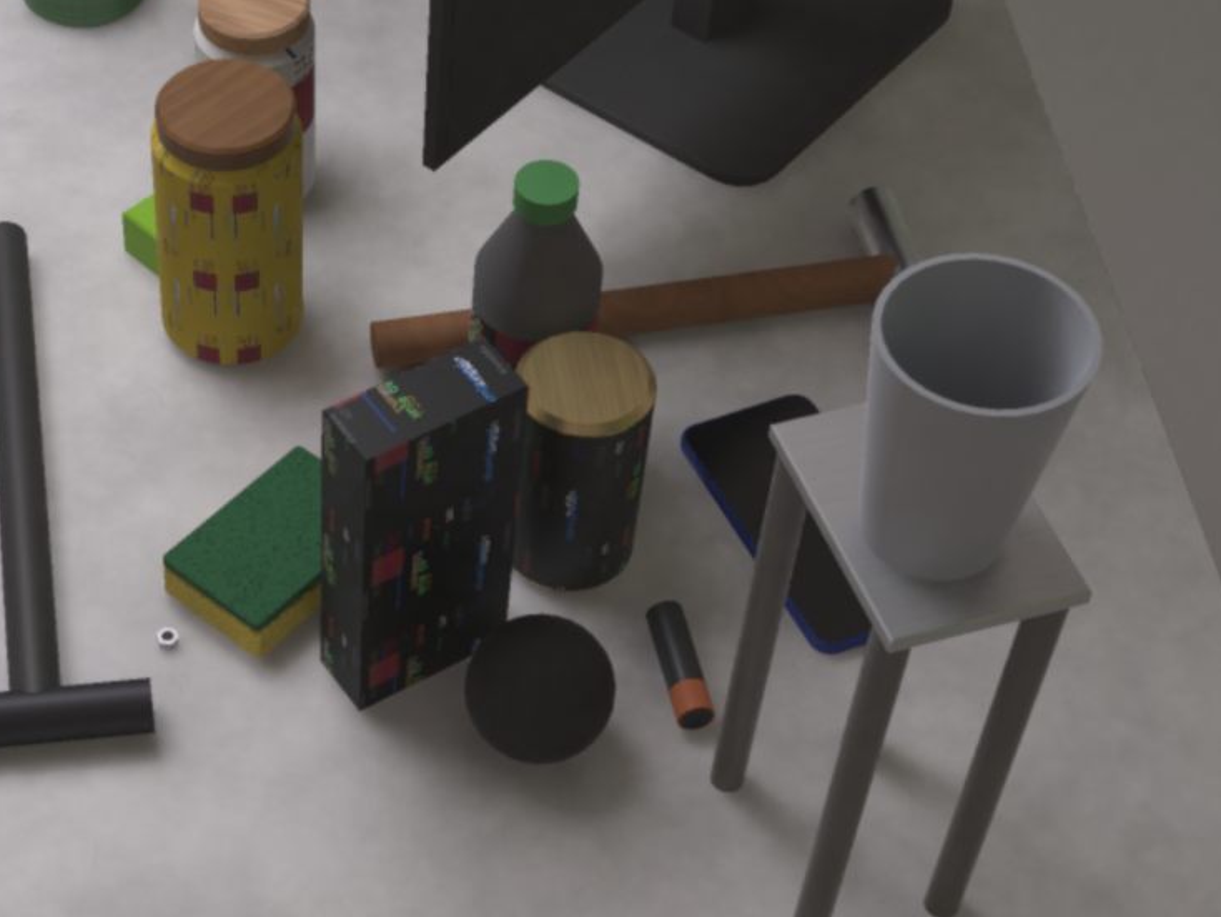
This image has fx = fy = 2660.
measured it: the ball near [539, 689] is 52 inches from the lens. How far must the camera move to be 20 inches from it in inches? 32 inches
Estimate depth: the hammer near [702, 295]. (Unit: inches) 60.7 inches
